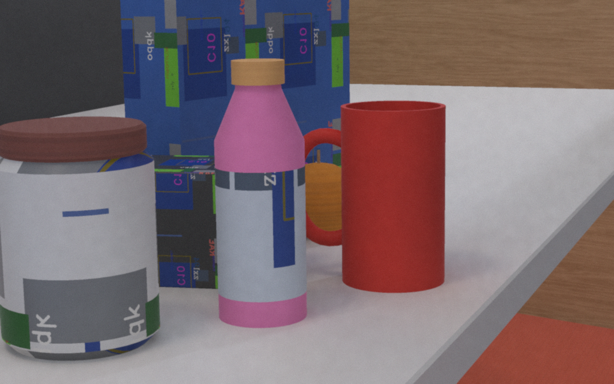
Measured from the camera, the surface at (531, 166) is 1.21 m away.
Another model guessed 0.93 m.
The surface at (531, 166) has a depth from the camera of 1.21 m.
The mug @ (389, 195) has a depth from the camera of 0.71 m.
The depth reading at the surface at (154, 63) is 0.82 m.
